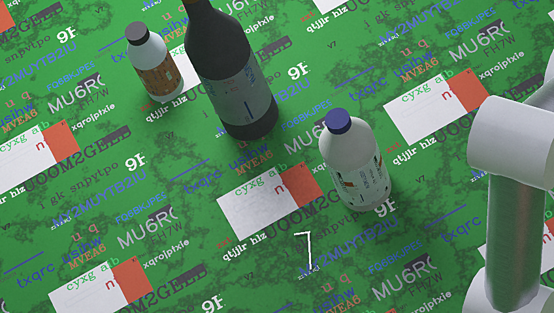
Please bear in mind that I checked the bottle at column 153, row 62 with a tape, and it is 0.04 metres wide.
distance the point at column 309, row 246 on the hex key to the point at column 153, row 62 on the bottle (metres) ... 0.26
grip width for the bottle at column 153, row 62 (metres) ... 0.04
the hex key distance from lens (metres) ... 1.77
